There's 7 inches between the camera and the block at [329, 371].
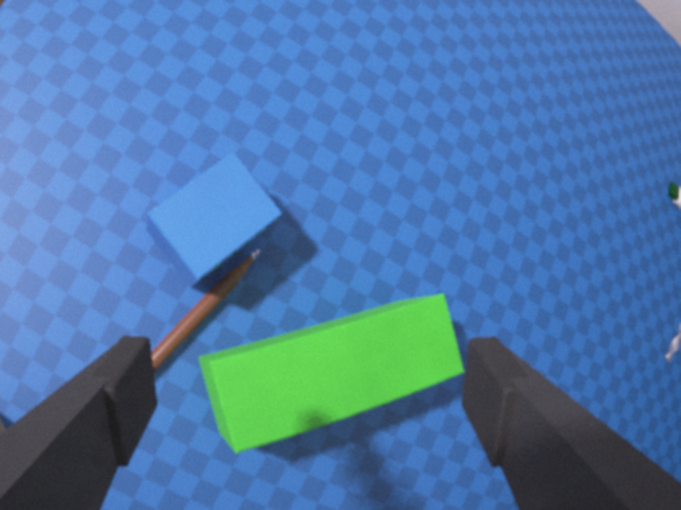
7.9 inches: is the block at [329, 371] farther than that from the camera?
nope
